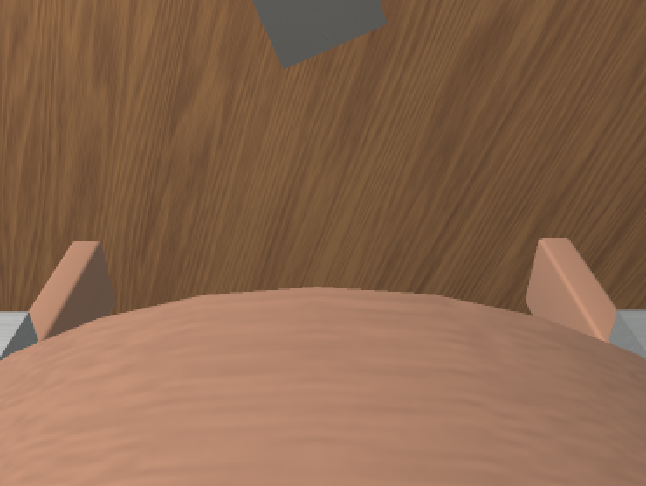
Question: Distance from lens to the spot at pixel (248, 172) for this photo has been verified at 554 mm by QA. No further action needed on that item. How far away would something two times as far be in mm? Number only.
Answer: 1108

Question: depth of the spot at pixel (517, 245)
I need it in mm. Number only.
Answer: 607

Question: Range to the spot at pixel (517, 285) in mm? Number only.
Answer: 635

